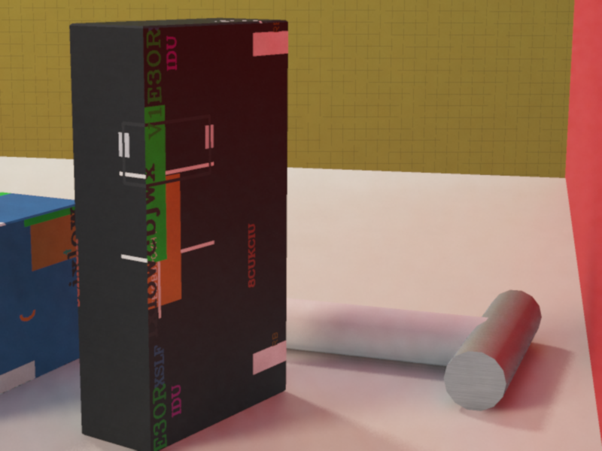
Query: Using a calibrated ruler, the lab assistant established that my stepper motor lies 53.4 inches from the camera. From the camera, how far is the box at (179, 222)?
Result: 18.3 inches or so.
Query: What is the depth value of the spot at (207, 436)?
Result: 19.2 inches.
